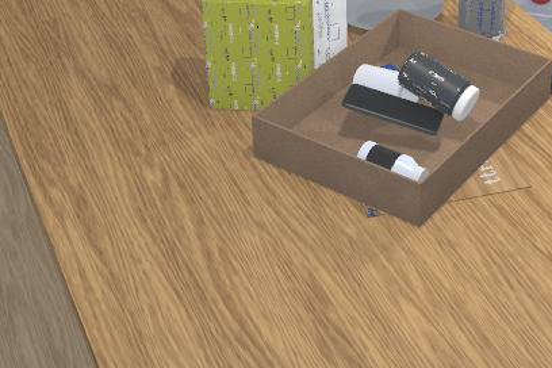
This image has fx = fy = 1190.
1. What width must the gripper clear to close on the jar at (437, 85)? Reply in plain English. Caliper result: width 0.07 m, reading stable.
From what you told me, 0.07 m.
